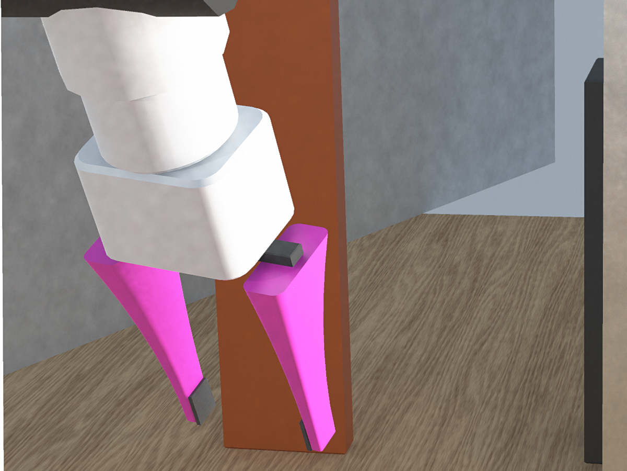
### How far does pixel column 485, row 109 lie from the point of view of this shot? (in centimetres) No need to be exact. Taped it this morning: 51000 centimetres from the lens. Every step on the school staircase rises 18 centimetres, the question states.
I think there's been a mix-up: it looks like 505 centimetres, not 51000 centimetres.

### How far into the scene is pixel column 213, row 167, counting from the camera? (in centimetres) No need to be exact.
The camera is 73 centimetres from pixel column 213, row 167.

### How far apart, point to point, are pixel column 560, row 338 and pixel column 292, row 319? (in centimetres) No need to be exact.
Around 312 centimetres.

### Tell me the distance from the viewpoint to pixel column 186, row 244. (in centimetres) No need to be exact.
I'd say 75 centimetres.

